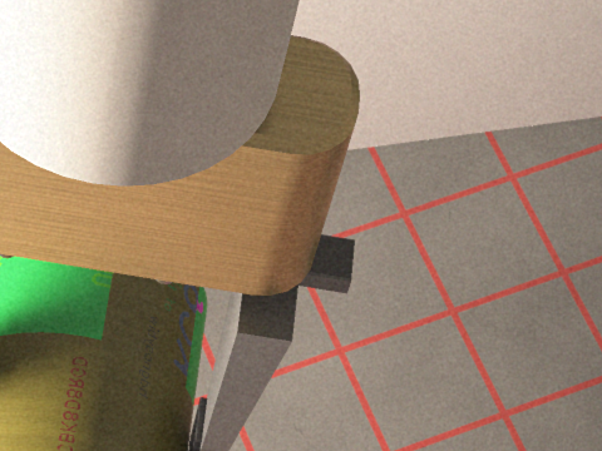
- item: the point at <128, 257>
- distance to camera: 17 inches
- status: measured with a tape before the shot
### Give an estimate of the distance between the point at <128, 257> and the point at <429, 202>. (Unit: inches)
about 14.7 inches

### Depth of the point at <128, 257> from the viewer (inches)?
17 inches

